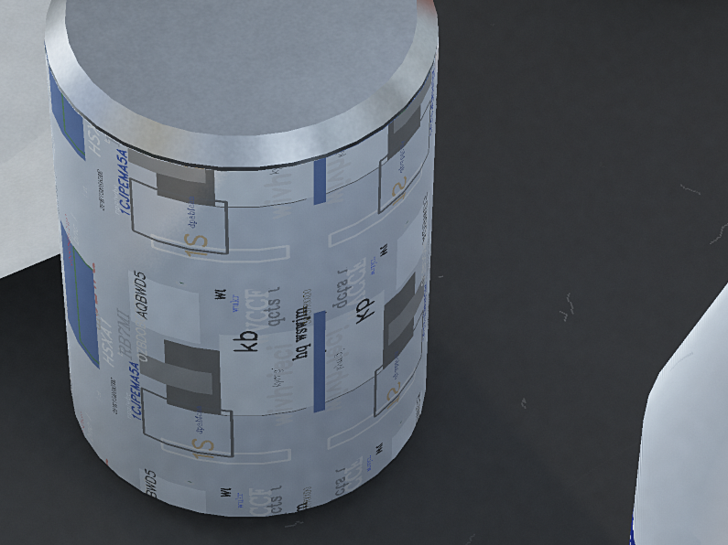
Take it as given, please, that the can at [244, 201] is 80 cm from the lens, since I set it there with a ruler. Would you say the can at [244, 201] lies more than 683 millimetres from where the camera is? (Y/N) Y
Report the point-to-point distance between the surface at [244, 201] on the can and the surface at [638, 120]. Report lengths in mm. 222
